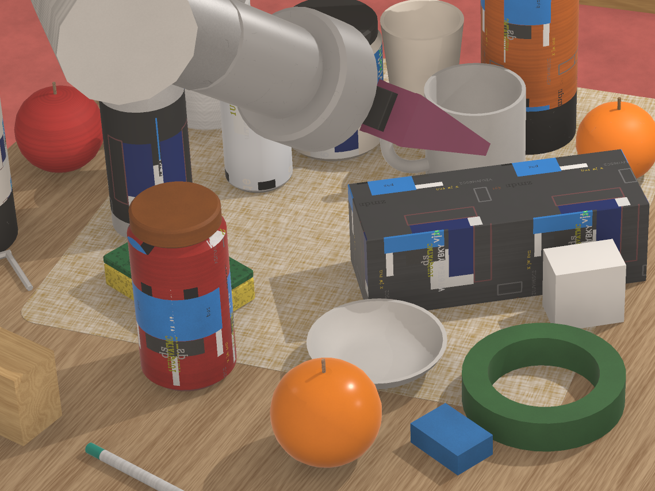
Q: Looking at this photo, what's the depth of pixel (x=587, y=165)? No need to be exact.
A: Approx. 175 cm
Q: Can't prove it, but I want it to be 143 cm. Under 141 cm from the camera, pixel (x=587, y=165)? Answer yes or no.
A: No
